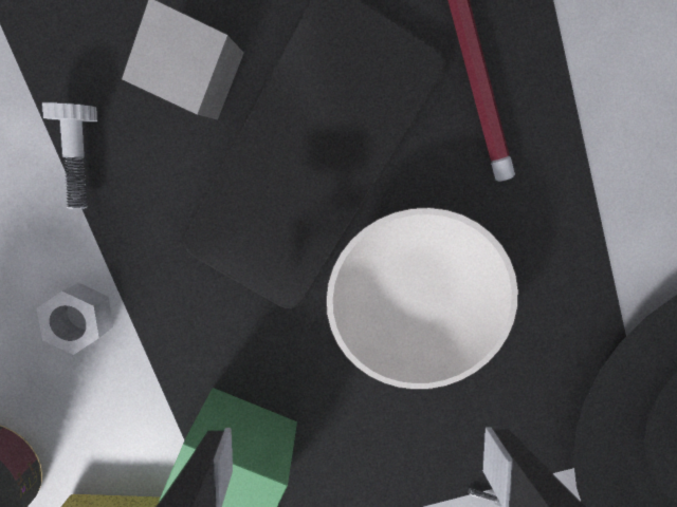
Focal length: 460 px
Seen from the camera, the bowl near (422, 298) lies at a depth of 25.7 cm.
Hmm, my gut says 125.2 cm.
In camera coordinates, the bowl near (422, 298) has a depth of 25.7 cm.
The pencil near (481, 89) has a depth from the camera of 22.9 cm.
